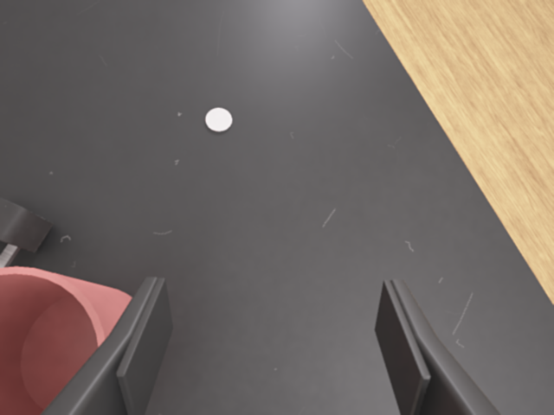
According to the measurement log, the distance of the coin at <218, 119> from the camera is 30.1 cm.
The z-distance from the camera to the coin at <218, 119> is 30.1 cm.
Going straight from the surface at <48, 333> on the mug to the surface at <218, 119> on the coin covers 19.3 cm.
